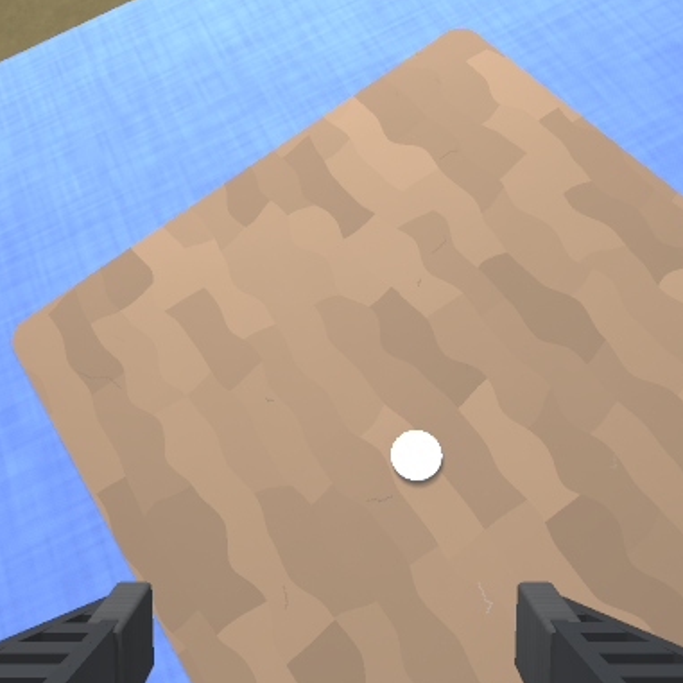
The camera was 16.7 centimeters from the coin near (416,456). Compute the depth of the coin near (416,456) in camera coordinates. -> 16.7 centimeters.
